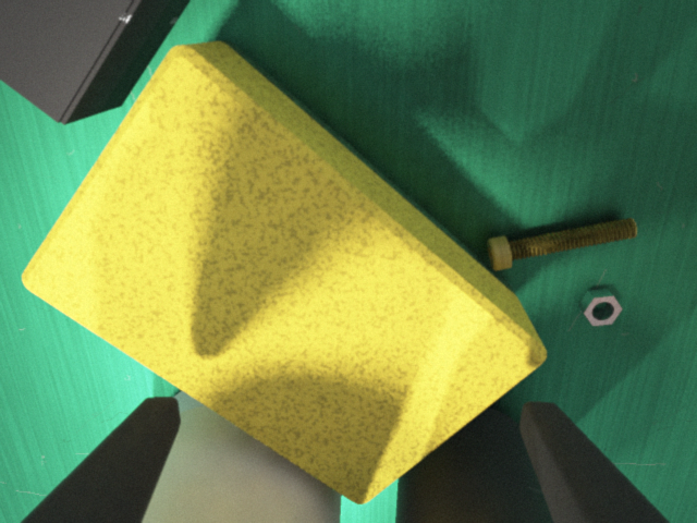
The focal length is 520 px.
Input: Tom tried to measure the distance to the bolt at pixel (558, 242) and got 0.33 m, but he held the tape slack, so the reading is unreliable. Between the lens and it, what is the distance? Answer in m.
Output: ~0.146 metres
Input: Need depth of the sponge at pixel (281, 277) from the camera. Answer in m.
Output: ~0.12 metres
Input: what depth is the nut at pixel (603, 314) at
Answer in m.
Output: ~0.16 metres
